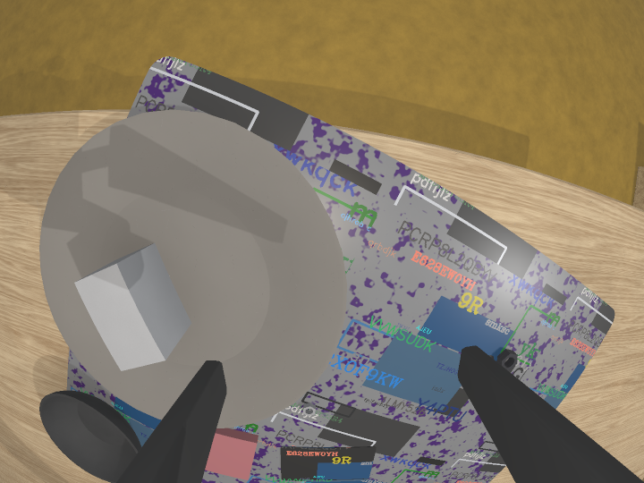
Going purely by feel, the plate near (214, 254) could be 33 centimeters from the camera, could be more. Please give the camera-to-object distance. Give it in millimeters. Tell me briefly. Roughly 208 millimeters.
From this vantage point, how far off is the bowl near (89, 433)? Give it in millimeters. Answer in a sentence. The camera is 244 millimeters from the bowl near (89, 433).
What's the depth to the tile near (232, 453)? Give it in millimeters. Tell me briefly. 241 millimeters.
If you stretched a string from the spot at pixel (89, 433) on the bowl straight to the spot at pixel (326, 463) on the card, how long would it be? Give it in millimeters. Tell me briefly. Close to 246 millimeters.
